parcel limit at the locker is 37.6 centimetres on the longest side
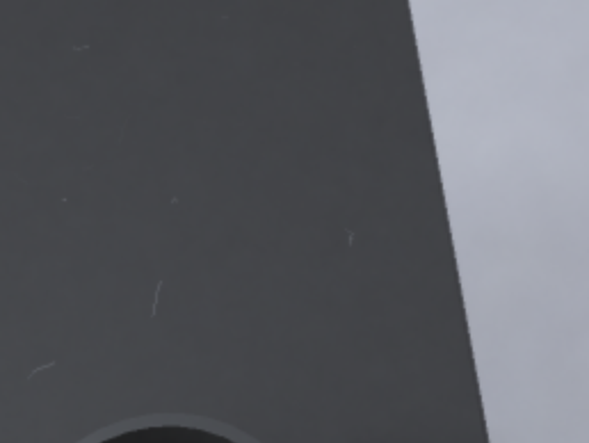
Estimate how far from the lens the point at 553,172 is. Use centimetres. 127.5 centimetres.
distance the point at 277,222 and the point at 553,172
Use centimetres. 106.4 centimetres.
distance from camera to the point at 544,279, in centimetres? 117.9 centimetres.
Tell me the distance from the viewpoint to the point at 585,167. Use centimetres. 127.3 centimetres.
